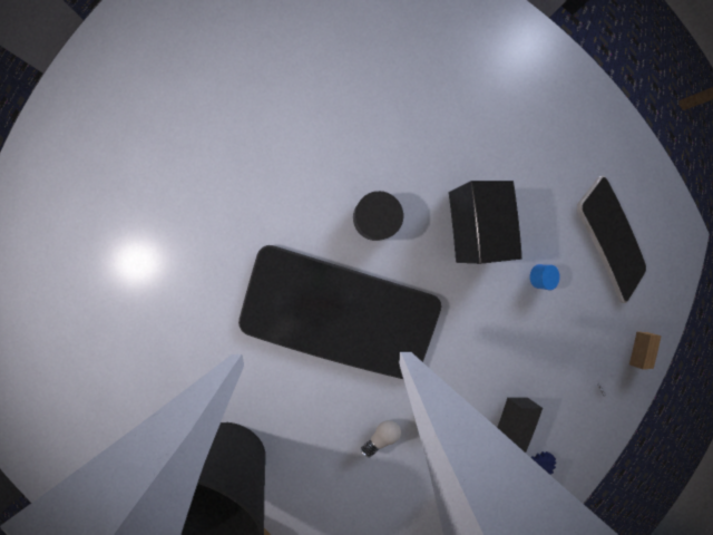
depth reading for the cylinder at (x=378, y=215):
0.24 m.
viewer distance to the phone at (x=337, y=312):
0.25 m.
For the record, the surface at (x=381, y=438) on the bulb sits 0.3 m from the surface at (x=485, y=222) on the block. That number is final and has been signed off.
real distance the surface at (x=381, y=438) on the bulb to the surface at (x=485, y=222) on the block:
0.3 m.
